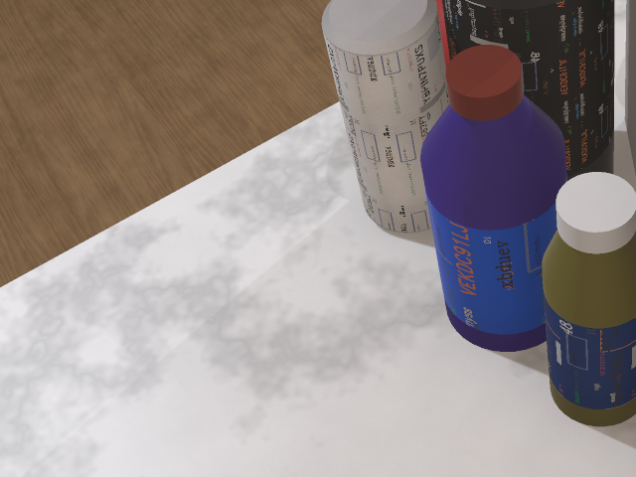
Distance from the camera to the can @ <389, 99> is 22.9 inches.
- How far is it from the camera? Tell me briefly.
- 22.9 inches, as you mentioned.
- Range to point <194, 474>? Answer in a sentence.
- It's 23.4 inches away.
